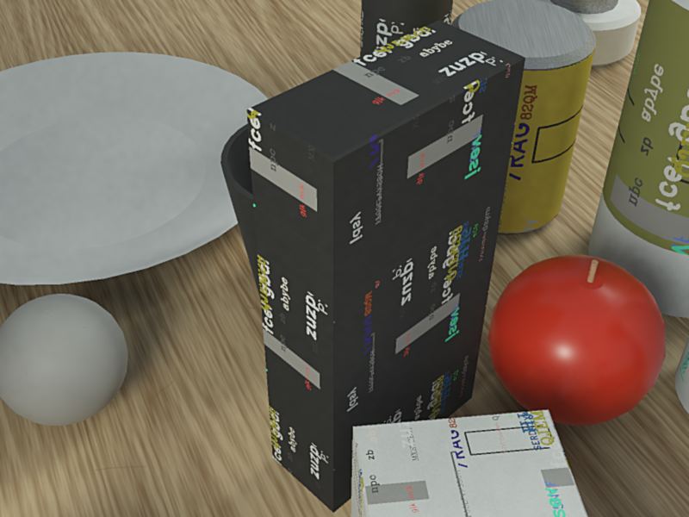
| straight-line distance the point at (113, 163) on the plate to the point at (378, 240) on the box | 11.9in |
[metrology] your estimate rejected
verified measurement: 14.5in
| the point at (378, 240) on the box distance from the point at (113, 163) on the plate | 14.5in |
